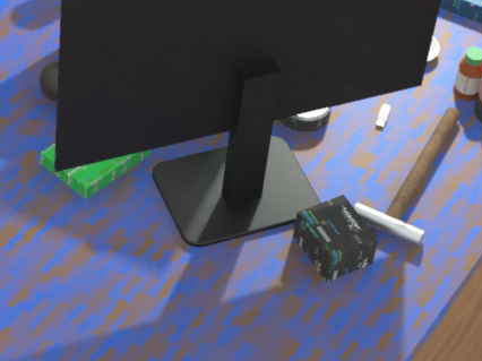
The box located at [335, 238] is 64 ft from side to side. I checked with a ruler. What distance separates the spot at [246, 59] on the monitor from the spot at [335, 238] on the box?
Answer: about 1 ft
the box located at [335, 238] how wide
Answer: I think there's been a mix-up: it looks like 0.3 ft, not 64 ft.
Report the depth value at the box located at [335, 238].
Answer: about 9.2 ft
